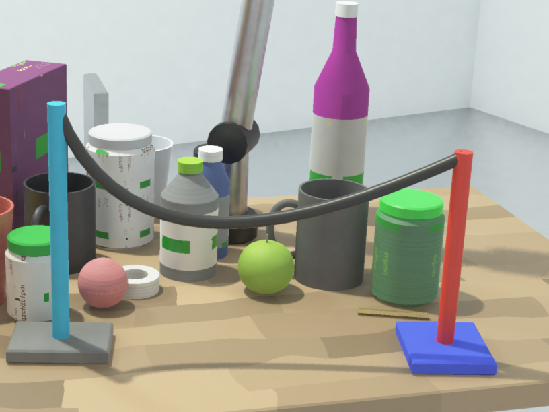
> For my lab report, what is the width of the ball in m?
0.05
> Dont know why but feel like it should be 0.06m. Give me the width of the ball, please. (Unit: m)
0.05
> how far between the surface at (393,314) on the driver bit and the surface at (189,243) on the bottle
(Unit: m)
0.25
